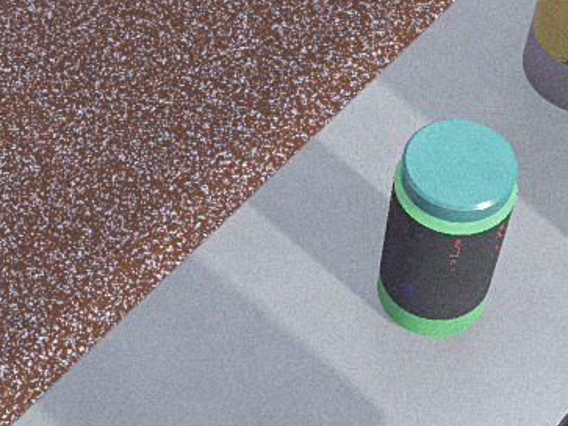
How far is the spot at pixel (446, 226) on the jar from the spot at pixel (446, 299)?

7.2 centimetres

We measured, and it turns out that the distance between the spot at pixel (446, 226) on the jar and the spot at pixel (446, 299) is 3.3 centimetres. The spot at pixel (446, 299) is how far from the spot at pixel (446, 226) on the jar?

3.3 centimetres

